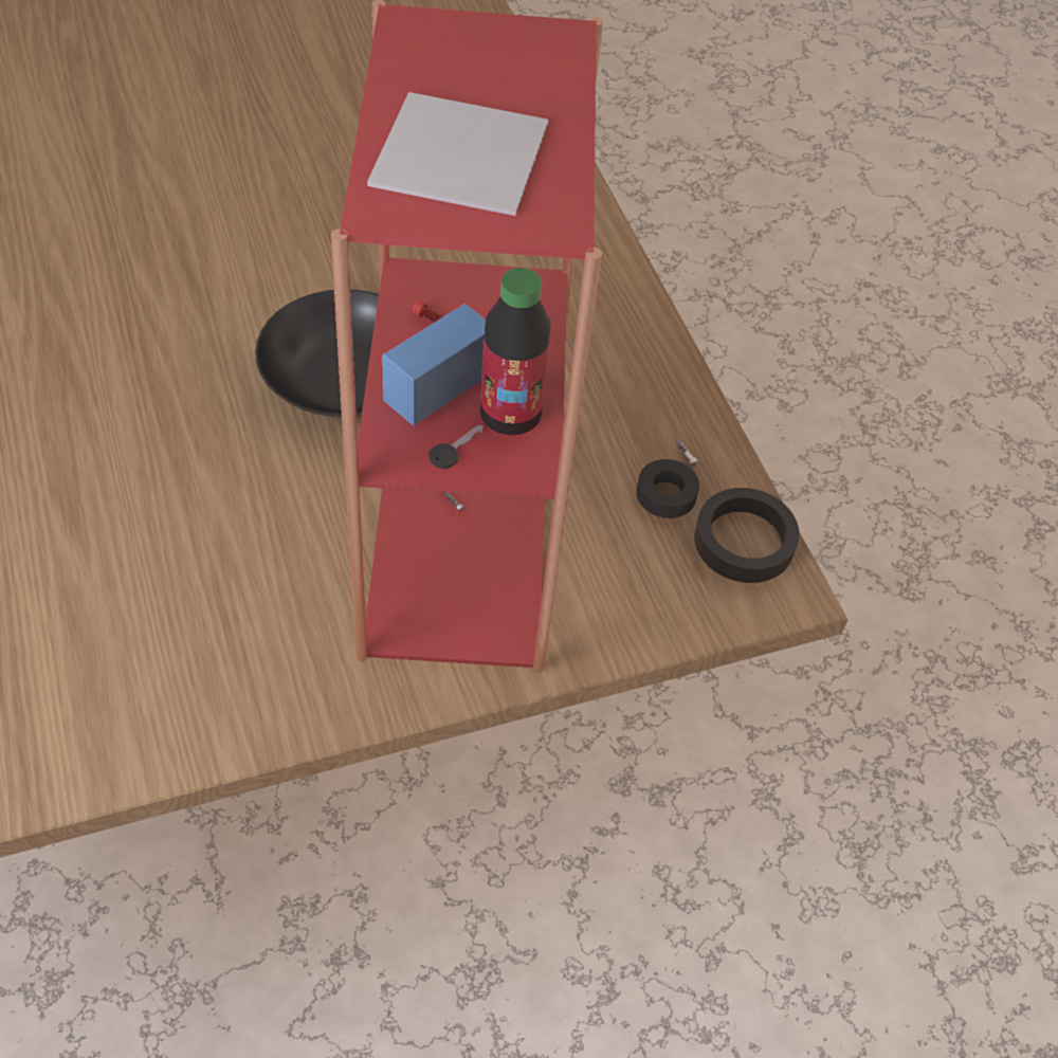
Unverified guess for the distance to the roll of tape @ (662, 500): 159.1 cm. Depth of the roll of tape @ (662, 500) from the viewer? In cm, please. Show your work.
Physical size: about 6.0 cm
Edge pixels: (638, 481), (696, 495)
Apparent size = sqrt((696 - 638)^2 + (495 - 481)^2) = 60 px
Focal length: about 1440 px
Distance from the camera = focal length * physical size / apparent size = 1440 * 6.0 / 60 = 144.0 cm
